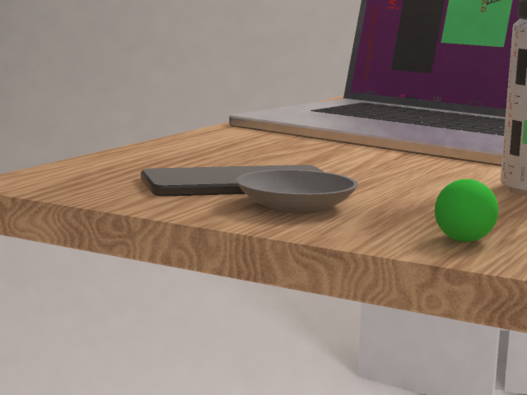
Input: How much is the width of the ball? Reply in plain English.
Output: 38mm
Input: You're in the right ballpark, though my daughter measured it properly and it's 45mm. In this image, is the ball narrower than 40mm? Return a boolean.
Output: False
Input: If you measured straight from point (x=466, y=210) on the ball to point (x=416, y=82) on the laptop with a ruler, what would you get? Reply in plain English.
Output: 720mm
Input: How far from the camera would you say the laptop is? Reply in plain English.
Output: 1427mm from the camera.
